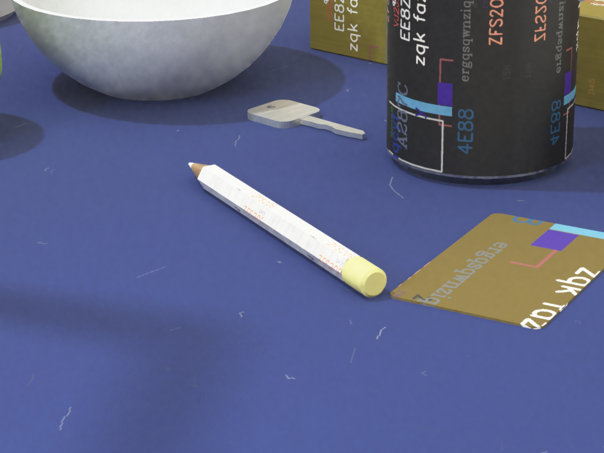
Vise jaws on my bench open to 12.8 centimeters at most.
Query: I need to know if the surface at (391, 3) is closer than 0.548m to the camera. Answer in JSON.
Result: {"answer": false}
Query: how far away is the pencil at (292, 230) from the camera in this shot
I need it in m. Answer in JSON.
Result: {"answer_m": 0.598}
